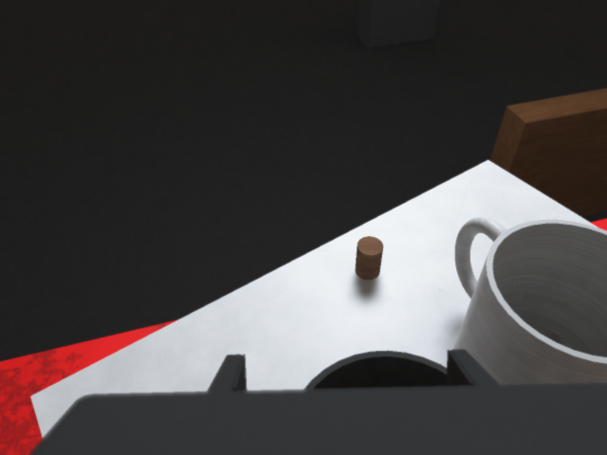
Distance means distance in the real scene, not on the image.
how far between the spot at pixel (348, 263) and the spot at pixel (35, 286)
152.4 centimetres

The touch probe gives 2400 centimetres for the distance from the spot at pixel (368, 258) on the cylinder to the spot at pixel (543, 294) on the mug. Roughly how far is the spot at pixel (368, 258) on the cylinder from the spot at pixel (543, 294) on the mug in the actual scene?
2400 centimetres can't be right. It looks like about 11.1 centimetres.

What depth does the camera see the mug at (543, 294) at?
29.7 centimetres

